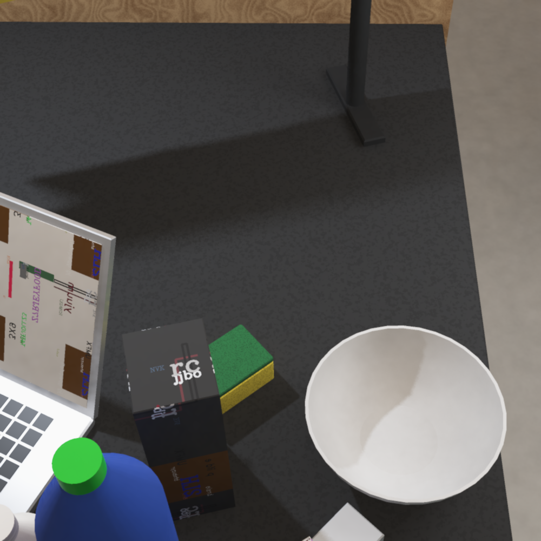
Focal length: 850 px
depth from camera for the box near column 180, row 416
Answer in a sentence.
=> The depth is 65.5 cm.
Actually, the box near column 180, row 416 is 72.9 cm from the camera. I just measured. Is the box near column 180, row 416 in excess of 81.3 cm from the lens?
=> No.
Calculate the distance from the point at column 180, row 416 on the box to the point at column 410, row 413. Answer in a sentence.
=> It comes to 33.2 cm.
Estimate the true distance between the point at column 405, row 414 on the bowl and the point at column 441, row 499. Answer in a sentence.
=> I get 15 cm.
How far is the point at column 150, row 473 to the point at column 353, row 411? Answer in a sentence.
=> It comes to 36.7 cm.
